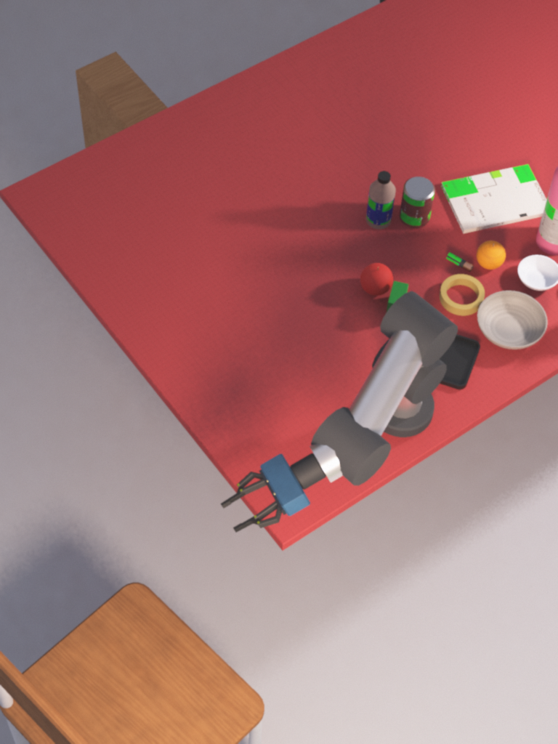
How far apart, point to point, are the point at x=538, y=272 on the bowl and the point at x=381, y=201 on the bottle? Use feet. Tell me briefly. approx 1.3 ft
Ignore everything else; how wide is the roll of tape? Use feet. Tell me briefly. Something like 0.3 ft.
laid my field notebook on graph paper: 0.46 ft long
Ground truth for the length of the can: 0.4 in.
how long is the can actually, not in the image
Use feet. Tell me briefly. Roughly 0.4 ft. The 0.4 in figure must have the wrong number or unit.
